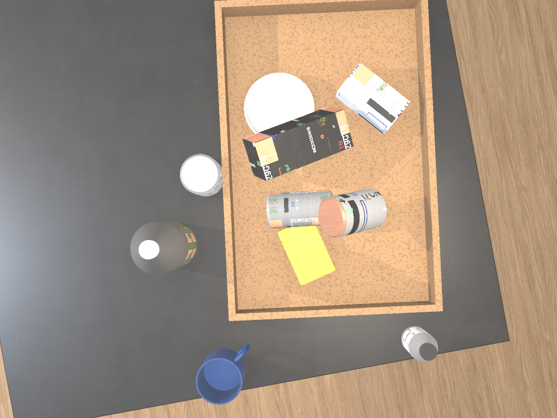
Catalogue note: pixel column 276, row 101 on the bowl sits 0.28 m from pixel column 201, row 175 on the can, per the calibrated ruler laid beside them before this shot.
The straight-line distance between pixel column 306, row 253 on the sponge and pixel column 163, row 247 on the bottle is 0.42 m.
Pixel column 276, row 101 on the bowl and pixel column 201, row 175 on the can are 0.28 m apart.
